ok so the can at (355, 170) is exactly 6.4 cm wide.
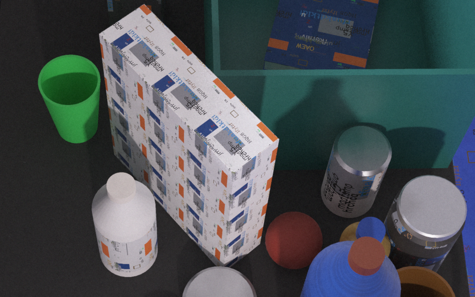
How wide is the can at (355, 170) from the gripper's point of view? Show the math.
True size = 6.4 cm, as given
There's nothing to calculate: the width is 6.4 cm.
